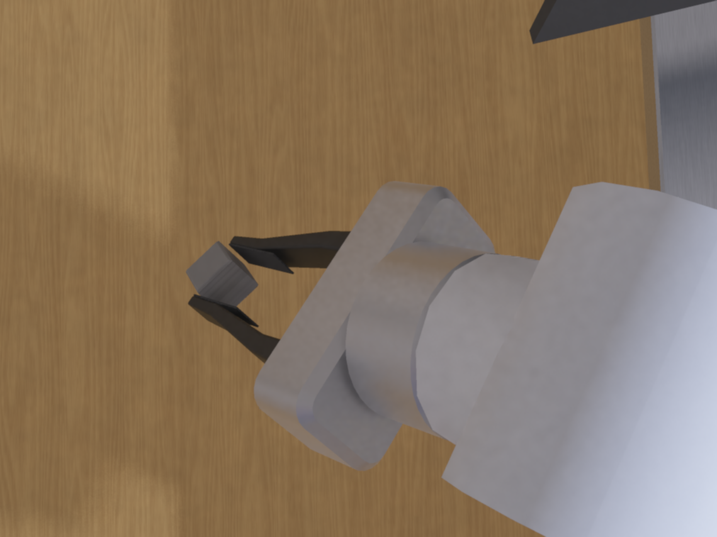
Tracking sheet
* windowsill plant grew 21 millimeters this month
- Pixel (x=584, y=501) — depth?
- Around 290 millimeters
